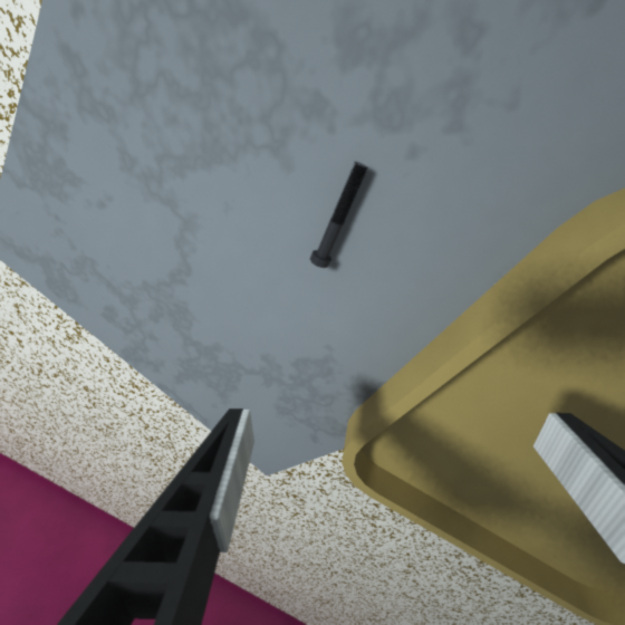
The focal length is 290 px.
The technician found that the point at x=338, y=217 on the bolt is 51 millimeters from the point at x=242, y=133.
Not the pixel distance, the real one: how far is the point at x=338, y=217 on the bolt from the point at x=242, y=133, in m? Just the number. 0.051
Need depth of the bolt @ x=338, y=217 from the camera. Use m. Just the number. 0.116
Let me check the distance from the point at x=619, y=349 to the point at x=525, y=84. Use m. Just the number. 0.112
